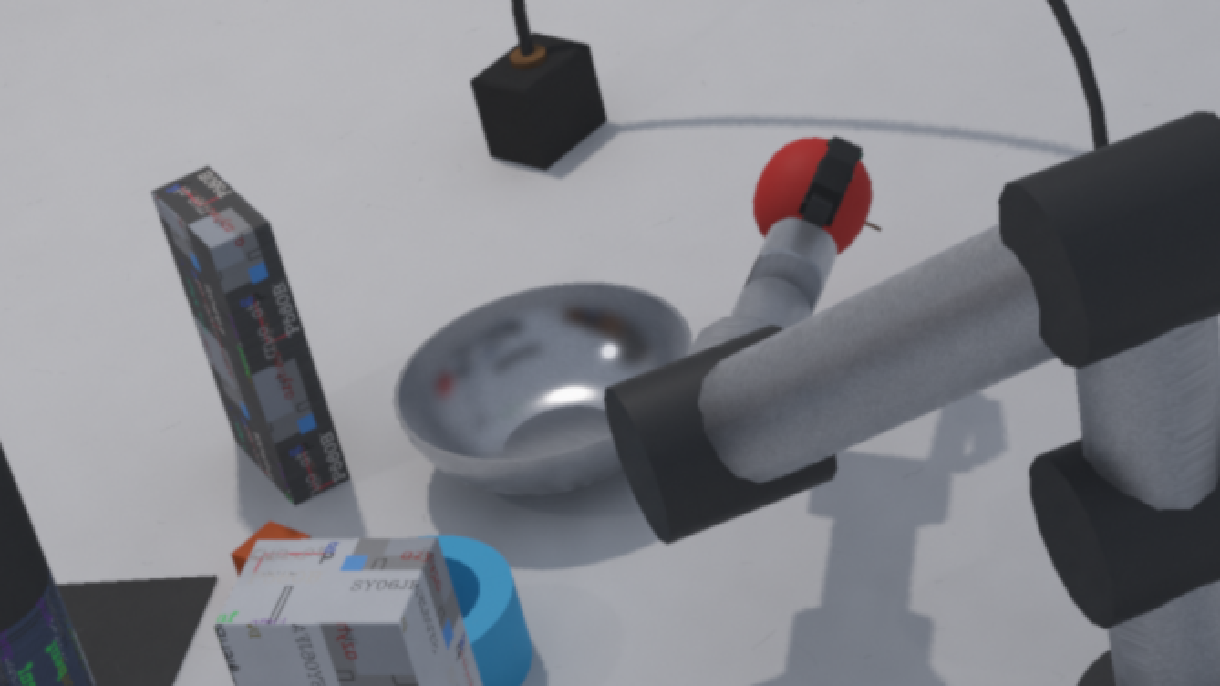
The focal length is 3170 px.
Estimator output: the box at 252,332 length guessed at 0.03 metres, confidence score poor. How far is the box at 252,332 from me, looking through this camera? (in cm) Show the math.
Actual size ≈ 20.1 cm
Edges: (198, 171), (309, 499)
Apparent size = √((309 − 198)² + (499 − 171)²) = 346 px
Depth = focal length × actual size / apparent size = 3170 × 20.1 / 346 = 184.2 cm
